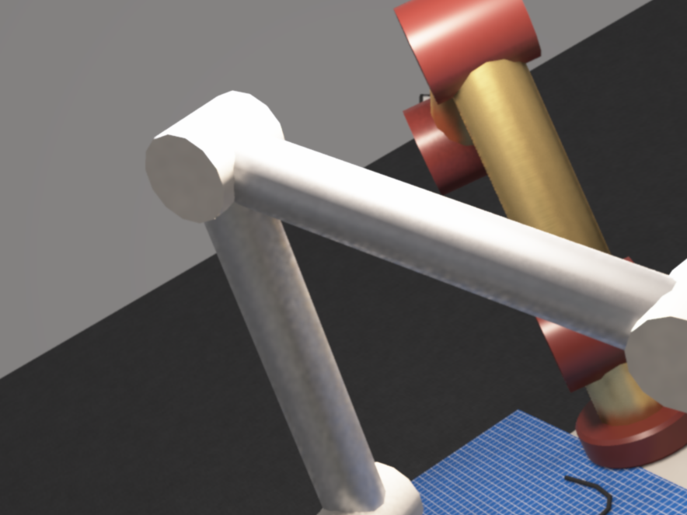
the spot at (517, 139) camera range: 116 cm
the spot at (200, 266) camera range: 547 cm
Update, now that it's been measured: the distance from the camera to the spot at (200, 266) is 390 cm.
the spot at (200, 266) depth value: 390 cm
